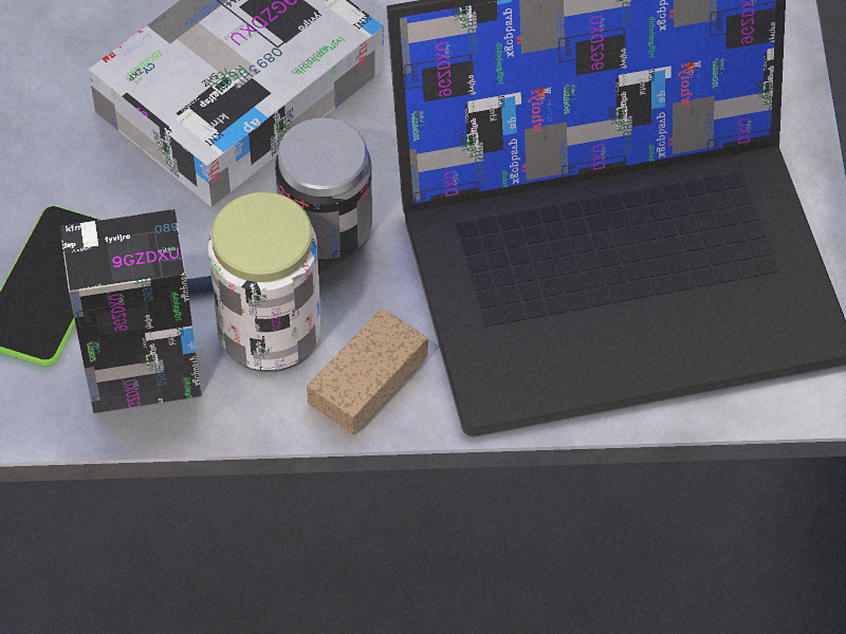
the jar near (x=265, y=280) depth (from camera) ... 1.97 m.
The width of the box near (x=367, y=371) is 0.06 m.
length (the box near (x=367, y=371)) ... 0.11 m.
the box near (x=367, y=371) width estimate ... 0.06 m.
